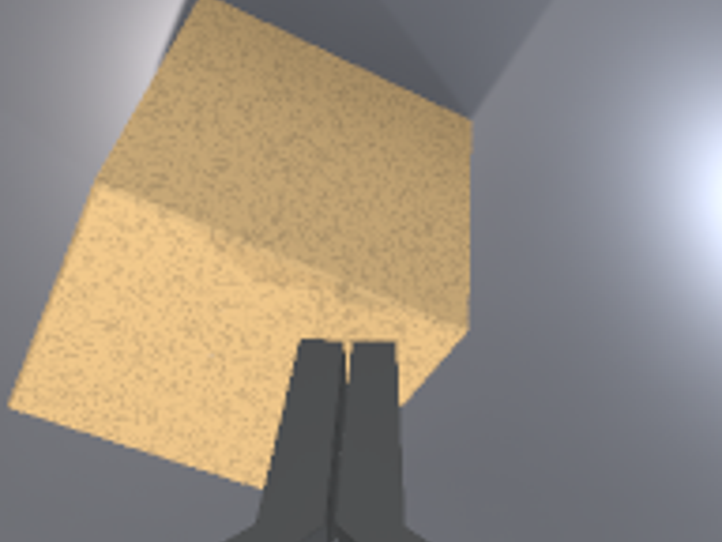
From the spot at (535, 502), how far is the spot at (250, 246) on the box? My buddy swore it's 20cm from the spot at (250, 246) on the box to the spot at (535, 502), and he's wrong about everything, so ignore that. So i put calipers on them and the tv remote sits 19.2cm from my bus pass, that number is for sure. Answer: 20.1cm
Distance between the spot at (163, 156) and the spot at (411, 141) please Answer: 5.5cm
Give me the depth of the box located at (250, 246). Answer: 13.7cm
